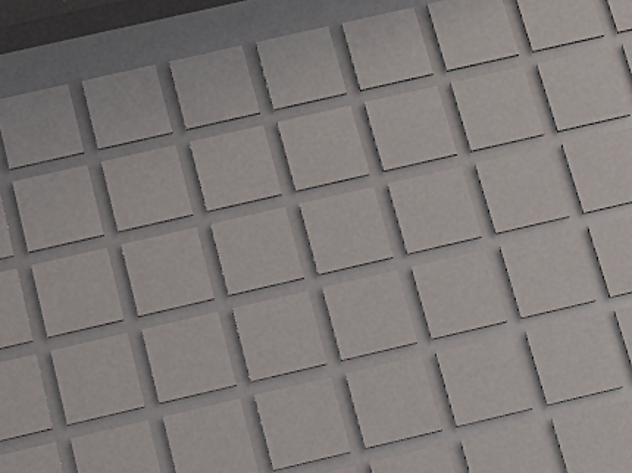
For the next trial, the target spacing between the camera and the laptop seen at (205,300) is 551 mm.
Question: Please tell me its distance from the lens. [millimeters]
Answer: 449

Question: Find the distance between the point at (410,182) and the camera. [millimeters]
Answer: 460

